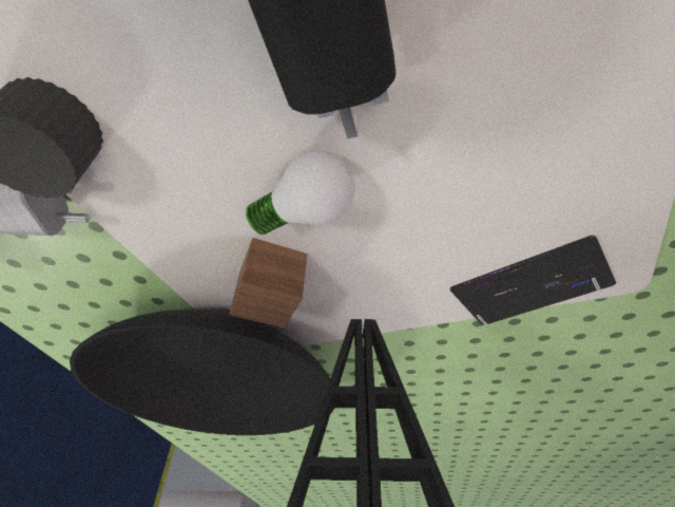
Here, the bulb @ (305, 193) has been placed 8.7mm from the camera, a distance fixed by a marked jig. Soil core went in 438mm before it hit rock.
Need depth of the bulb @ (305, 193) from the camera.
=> That 8.7mm doesn't fit this picture. I'd estimate 170mm.
